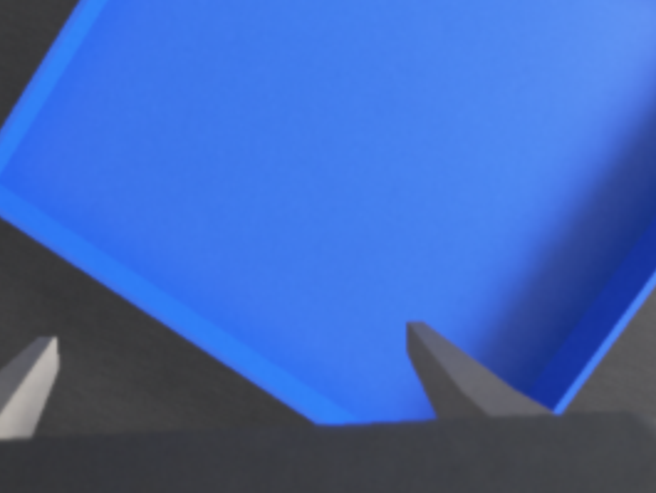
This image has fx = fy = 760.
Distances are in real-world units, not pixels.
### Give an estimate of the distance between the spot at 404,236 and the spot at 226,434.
34.2 cm

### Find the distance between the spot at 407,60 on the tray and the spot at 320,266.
11.6 cm

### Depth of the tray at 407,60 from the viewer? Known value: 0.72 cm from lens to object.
That 0.72 cm doesn't fit this picture. I'd estimate 38.7 cm.

